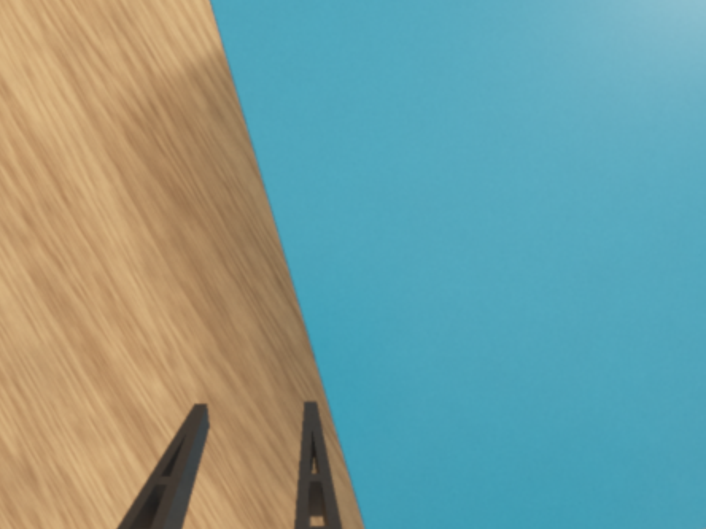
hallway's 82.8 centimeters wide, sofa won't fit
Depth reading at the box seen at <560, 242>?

24.4 centimeters

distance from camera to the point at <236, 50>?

23.4 centimeters

